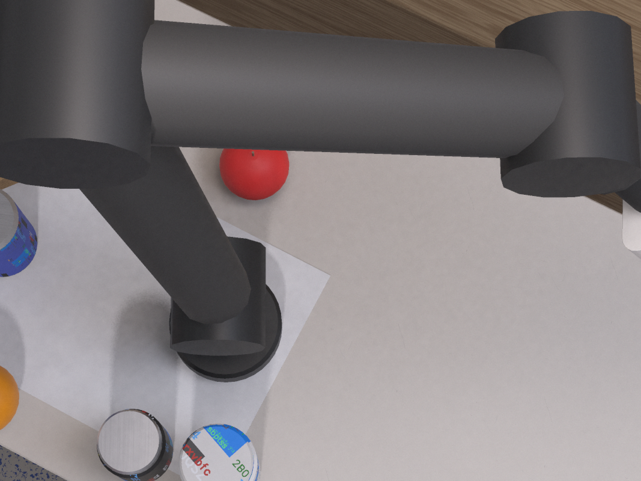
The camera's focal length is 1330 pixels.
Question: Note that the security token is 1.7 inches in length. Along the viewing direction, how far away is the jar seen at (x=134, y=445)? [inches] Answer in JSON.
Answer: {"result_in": 51.3}

